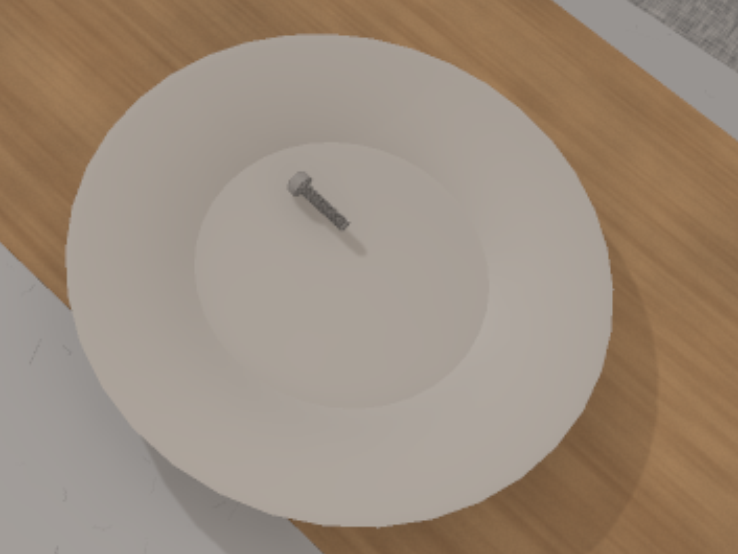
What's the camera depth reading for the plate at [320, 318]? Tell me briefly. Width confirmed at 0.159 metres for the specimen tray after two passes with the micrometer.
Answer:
The plate at [320, 318] has a depth from the camera of 0.264 metres.
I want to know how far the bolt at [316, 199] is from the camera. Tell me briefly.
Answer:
The camera sees the bolt at [316, 199] at a depth of 0.275 metres.
